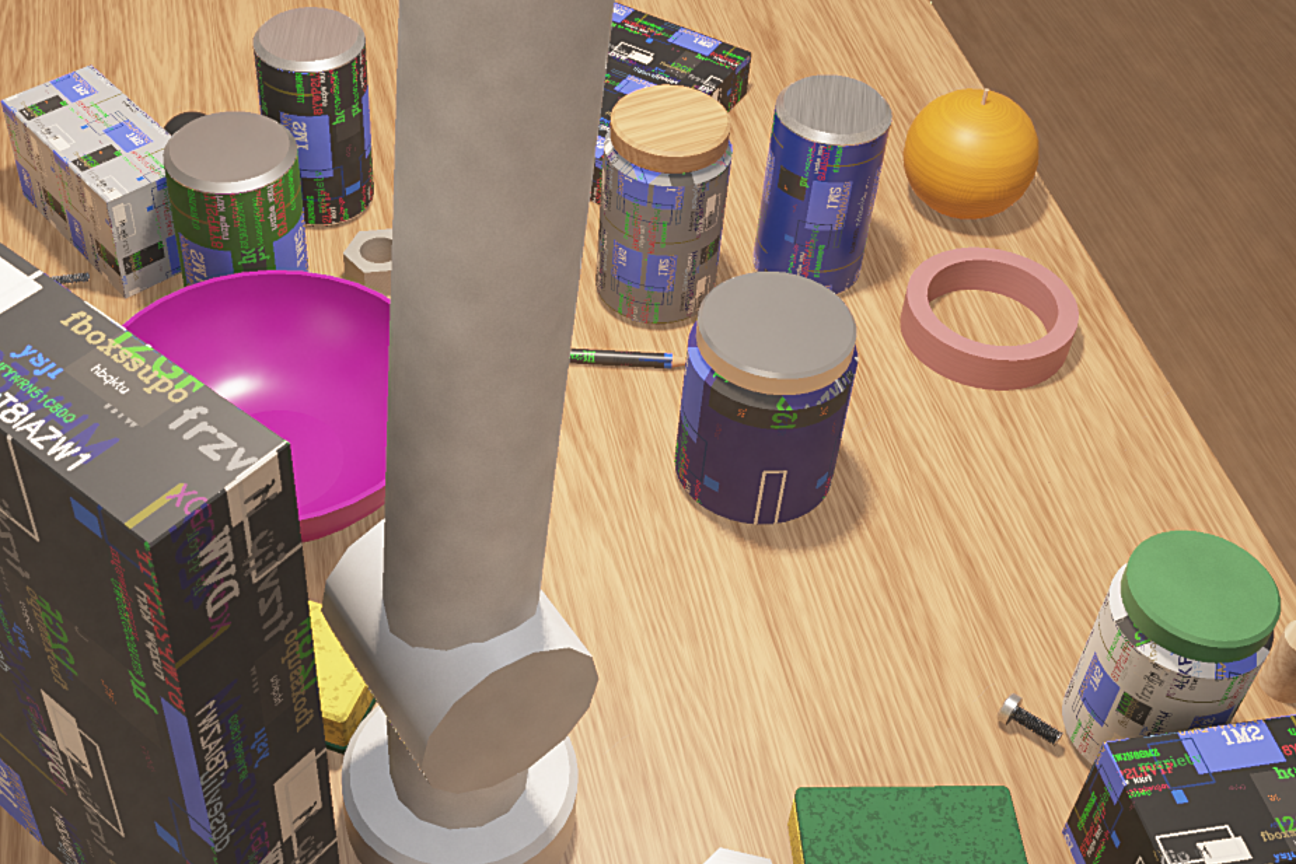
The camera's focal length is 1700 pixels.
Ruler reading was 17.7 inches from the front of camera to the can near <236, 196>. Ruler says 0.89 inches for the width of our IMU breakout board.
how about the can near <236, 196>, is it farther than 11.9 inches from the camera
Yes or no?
Yes

